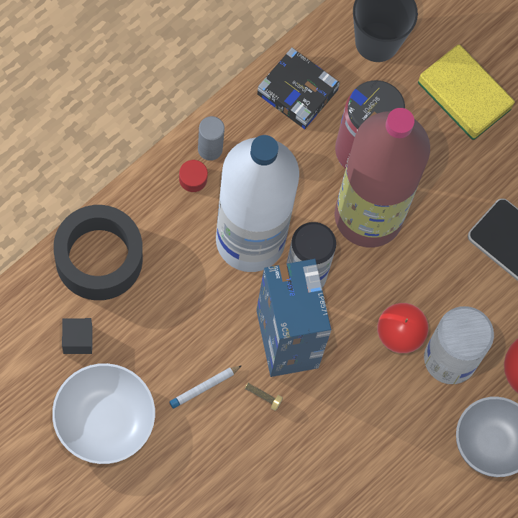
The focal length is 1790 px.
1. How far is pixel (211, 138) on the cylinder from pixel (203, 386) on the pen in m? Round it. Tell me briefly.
approx 0.3 m
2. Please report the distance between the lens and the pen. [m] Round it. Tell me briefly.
Looks like 2.2 m.
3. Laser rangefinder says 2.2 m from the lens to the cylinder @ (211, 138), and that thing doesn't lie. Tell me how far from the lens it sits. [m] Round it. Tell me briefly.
The stated value is 2.2 m.
